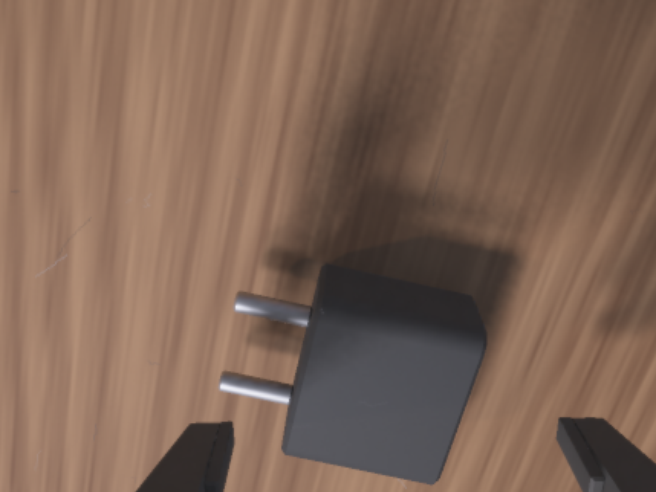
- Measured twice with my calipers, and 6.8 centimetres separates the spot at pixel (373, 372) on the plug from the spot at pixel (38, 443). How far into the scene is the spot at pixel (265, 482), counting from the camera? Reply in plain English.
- The depth is 12.3 centimetres.
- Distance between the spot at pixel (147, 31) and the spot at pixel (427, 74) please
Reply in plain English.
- I get 4 centimetres.
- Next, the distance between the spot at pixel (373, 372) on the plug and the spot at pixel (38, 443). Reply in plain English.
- 6.8 centimetres, as you mentioned.
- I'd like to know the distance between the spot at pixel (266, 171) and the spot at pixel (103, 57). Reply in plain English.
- 2.9 centimetres
